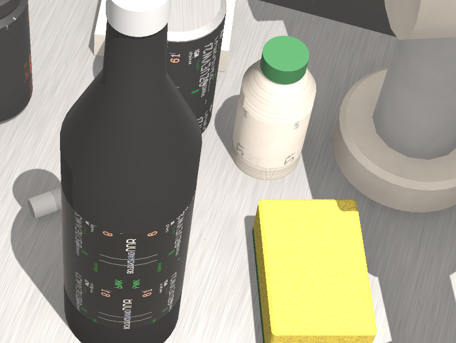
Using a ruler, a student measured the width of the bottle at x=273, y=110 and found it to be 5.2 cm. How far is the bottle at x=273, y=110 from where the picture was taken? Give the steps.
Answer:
Physical size = 5.2 cm (your figure)
Endpoints: (239, 99), (310, 116)
Size in pixels = sqrt((310 - 239)**2 + (116 - 99)**2) = 73 px
Focal length ~ 1220 px
Distance = focal length * physical size / size in pixels = 1220 * 5.2 / 73 = 86.9 cm
